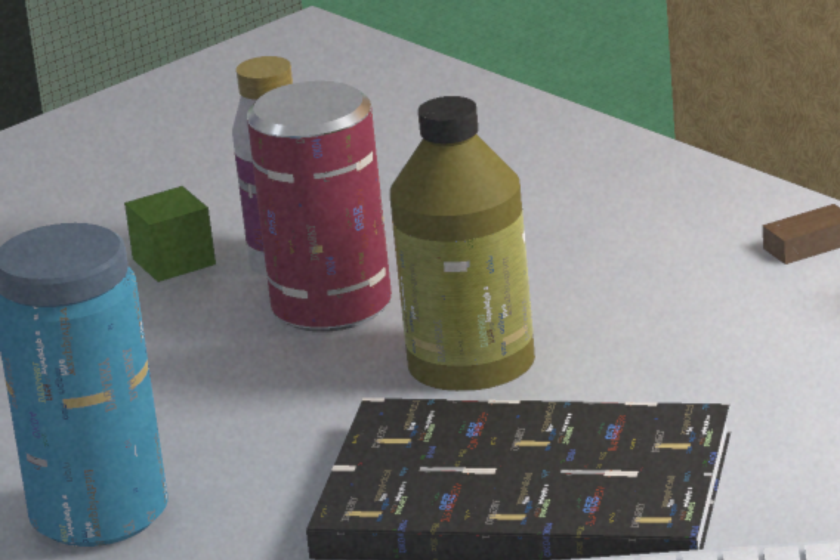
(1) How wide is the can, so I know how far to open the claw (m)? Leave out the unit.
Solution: 0.07
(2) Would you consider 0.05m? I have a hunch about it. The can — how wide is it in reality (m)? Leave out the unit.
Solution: 0.07
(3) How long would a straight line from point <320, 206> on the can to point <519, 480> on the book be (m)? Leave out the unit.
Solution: 0.23
